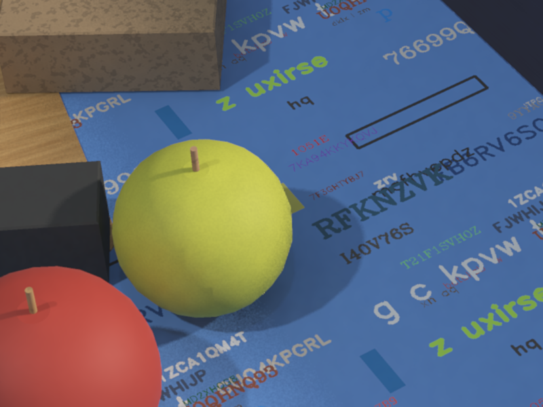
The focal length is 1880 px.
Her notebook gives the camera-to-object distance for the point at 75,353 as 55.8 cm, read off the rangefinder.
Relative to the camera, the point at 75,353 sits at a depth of 55.8 cm.
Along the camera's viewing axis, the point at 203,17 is 70.6 cm out.
